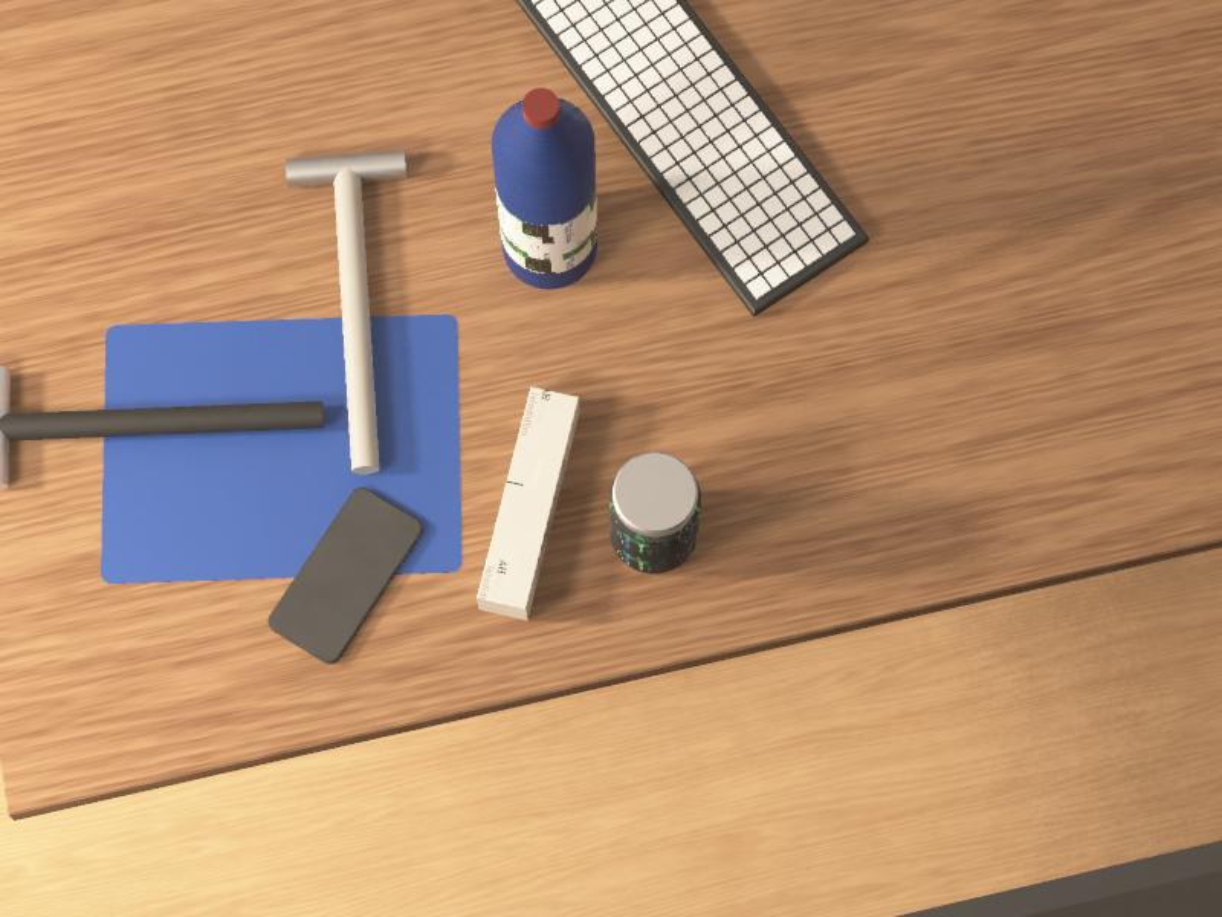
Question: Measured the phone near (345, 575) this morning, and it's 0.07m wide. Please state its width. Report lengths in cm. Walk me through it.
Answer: Real span ≈ 7.0 cm, as given
There's nothing to calculate: the width is 7.0 cm.
